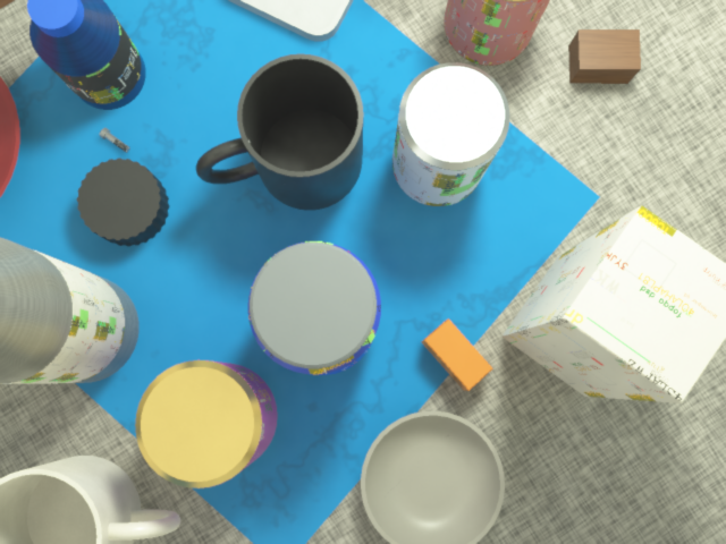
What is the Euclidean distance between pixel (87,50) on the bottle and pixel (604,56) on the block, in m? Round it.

0.35

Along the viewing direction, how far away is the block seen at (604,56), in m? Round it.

0.64

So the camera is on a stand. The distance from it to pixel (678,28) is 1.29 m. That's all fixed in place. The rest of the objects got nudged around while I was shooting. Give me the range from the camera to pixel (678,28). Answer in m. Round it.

1.29

